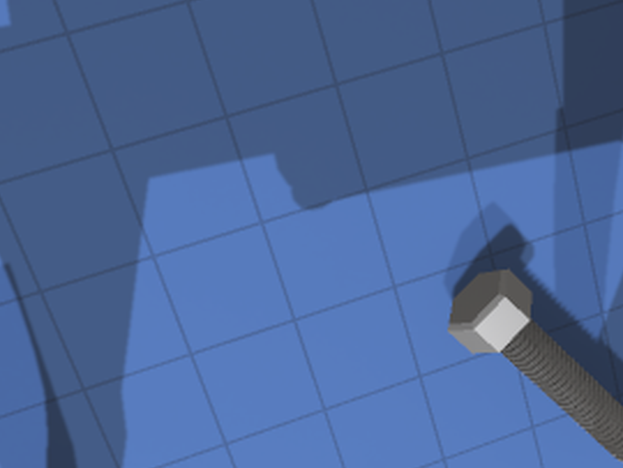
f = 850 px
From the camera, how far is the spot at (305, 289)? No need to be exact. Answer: 4 inches
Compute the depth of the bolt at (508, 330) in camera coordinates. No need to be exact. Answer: 4 inches
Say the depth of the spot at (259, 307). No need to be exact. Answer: 4 inches
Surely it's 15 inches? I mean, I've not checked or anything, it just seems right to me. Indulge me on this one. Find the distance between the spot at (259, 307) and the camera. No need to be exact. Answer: 4 inches
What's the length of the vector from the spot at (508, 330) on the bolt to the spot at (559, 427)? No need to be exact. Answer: 1 inch
